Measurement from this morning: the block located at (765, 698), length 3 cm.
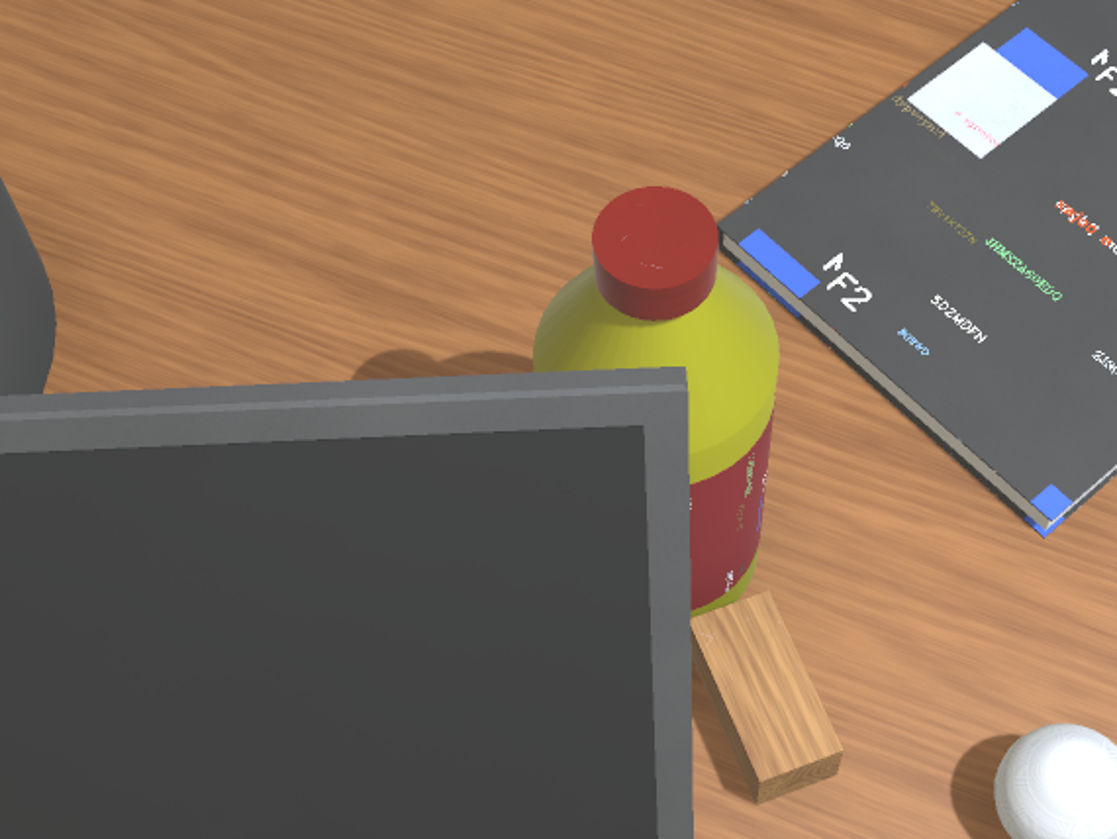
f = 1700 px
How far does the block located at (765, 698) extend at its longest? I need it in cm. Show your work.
Physical size ≈ 3.0 cm (your figure)
Answer: 3.0 cm
